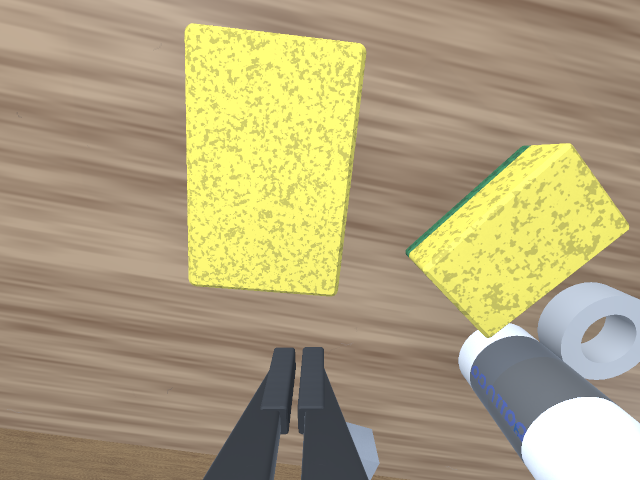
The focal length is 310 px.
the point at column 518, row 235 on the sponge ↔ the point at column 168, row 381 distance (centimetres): 22.1
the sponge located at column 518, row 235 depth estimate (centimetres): 14.5
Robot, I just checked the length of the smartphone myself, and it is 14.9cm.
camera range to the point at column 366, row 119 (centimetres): 16
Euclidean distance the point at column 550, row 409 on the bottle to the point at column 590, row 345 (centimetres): 9.5
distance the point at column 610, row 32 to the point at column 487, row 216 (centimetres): 11.5
